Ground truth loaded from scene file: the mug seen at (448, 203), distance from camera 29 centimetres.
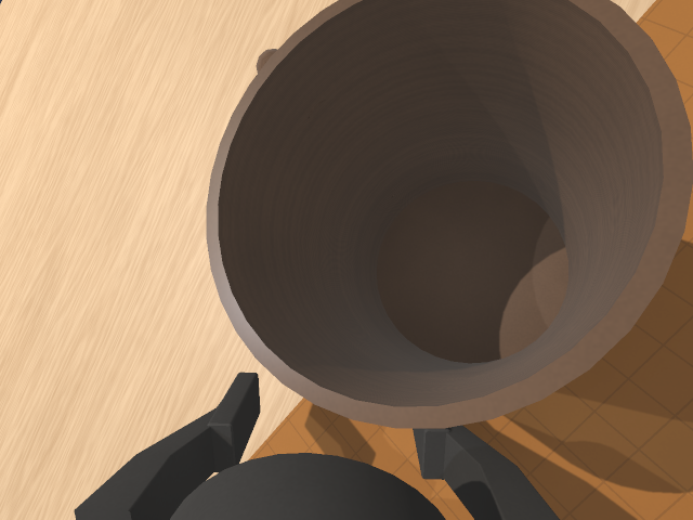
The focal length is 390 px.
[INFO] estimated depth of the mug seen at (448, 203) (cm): 29
